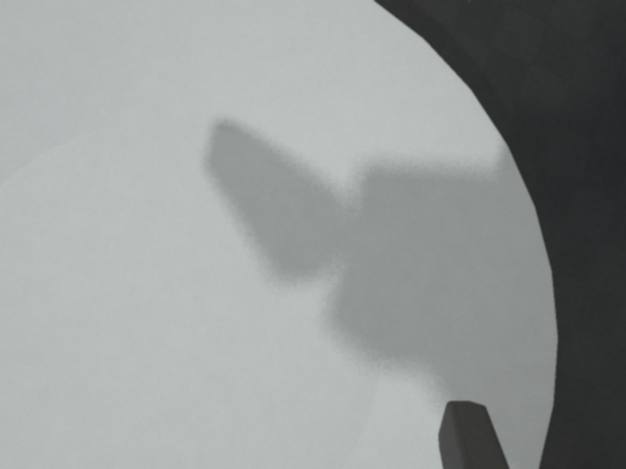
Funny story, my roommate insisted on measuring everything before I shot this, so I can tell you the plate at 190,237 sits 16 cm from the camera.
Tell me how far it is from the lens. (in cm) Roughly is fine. 16 cm
